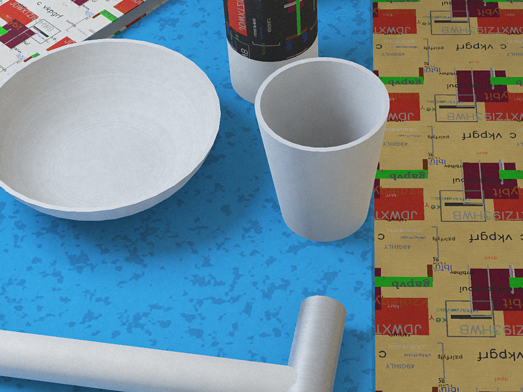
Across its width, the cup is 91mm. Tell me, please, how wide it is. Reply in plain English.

It's 91mm, as stated.

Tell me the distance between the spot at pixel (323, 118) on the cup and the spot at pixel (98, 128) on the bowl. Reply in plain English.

I get 210mm.

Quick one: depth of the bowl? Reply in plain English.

The camera is 1118mm from the bowl.

